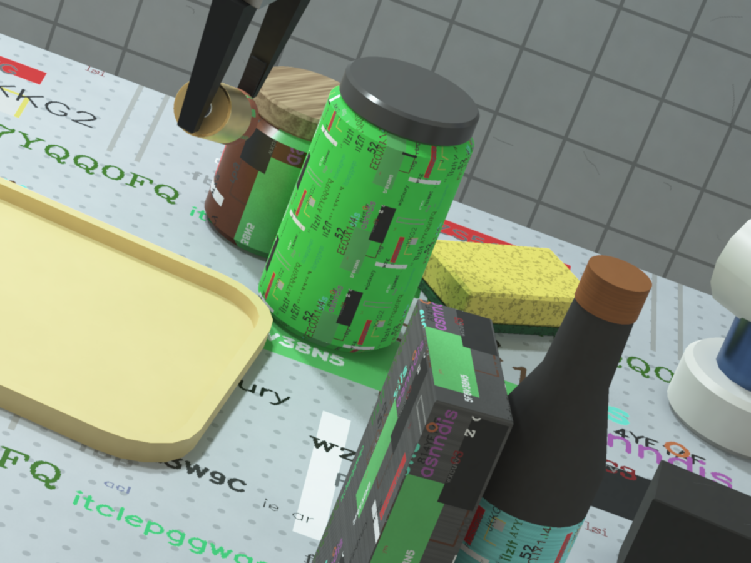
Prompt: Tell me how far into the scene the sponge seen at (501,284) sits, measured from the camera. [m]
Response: about 1.68 metres

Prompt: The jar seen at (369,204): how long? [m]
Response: about 0.17 metres

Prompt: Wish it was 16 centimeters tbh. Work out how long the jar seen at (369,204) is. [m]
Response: about 0.17 metres

